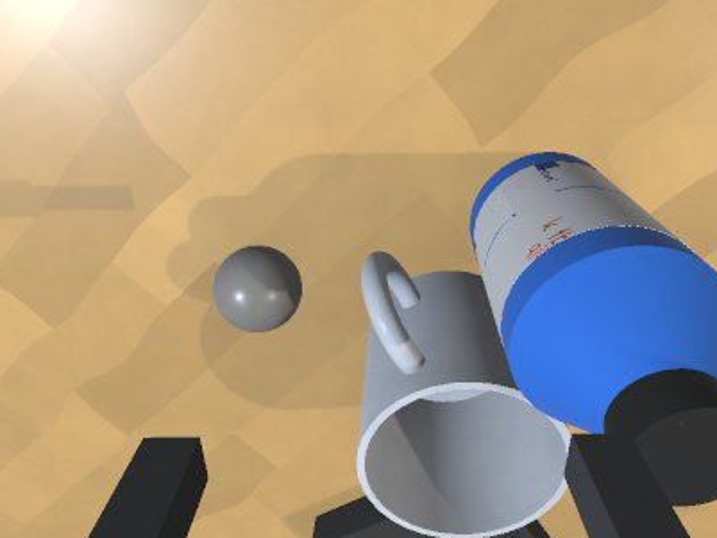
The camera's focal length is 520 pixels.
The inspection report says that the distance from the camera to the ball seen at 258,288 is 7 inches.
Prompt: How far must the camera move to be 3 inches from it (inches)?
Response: 4 inches

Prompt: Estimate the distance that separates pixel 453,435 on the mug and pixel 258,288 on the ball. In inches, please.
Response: 3.9 inches

